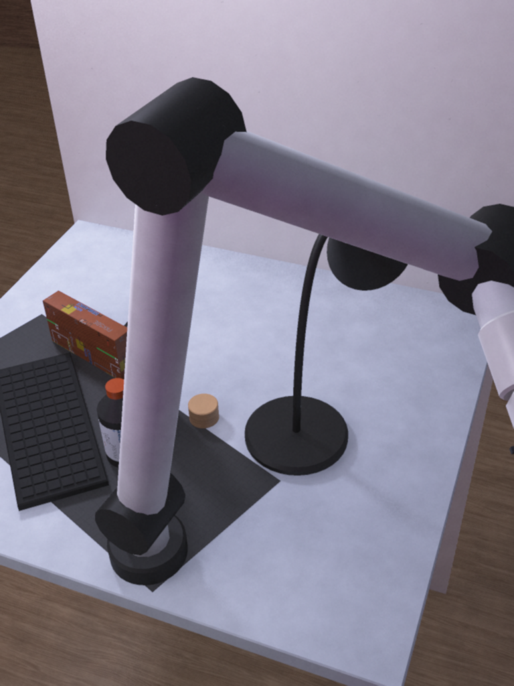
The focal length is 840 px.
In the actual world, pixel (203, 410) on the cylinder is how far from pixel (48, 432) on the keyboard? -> approx. 24 cm
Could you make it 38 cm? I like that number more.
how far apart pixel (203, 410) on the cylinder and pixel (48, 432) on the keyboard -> approx. 24 cm
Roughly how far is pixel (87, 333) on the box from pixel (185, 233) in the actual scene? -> approx. 70.1 cm
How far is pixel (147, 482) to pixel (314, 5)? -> approx. 78.7 cm
